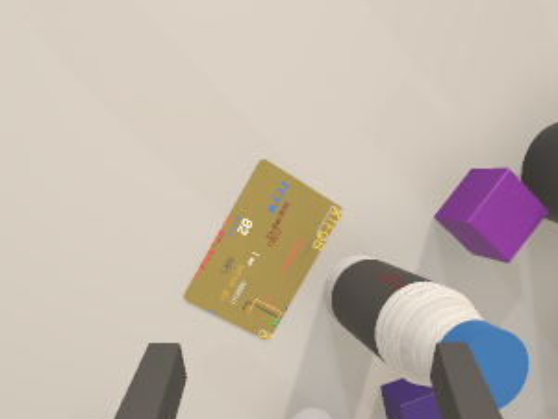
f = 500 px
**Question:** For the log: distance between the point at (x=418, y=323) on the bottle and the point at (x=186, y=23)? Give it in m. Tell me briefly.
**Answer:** About 0.179 m.

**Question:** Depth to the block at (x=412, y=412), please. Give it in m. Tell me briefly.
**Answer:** 0.265 m from the camera.

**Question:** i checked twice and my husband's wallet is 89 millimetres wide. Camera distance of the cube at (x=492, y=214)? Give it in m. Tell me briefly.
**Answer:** The cube at (x=492, y=214) sits about 0.258 m away.

